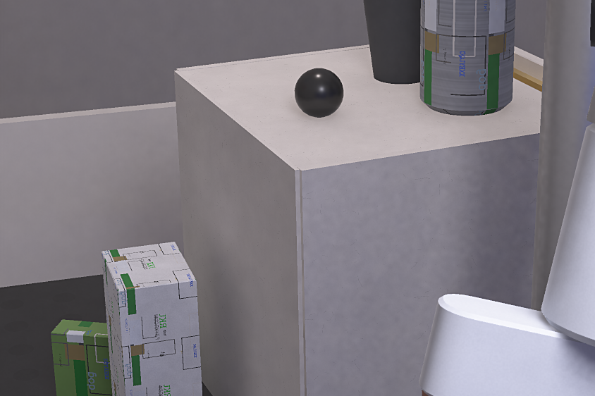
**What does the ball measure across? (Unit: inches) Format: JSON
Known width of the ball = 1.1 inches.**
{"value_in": 1.1}

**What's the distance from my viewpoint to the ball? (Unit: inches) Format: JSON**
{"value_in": 31.8}

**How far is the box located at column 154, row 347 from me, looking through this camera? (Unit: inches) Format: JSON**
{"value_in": 33.5}

